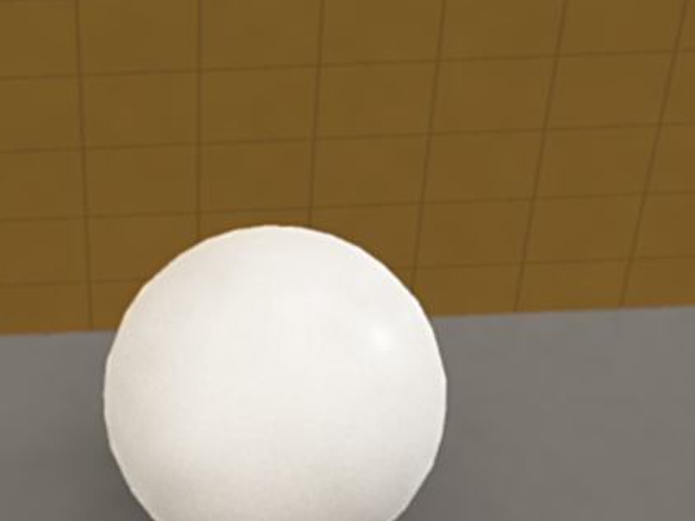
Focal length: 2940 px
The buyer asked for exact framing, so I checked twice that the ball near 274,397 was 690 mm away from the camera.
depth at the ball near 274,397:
690 mm.
